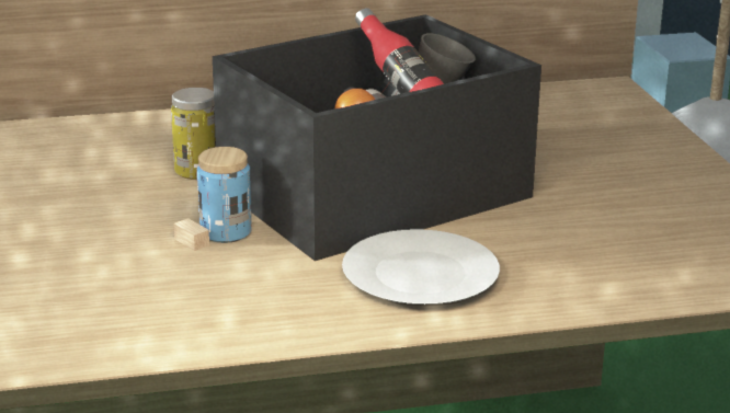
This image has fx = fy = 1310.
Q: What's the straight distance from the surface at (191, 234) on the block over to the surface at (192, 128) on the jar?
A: ~25cm
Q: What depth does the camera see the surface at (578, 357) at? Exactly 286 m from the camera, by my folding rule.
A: Roughly 286cm. The 286 m figure must have the wrong number or unit.
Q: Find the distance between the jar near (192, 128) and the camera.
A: Roughly 208cm.
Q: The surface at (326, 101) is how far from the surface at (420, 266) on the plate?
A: It comes to 41cm.
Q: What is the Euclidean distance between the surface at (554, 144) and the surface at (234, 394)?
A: Just about 90cm.
